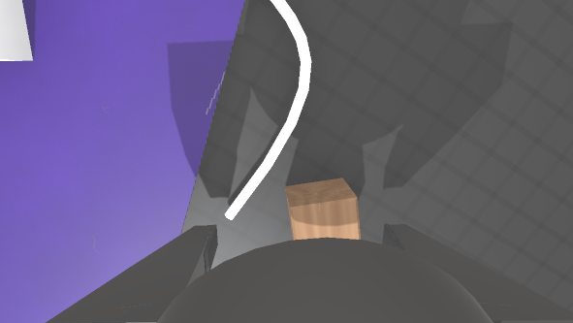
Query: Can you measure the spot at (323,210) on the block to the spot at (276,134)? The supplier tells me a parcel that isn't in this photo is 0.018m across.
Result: Just about 0.042m.
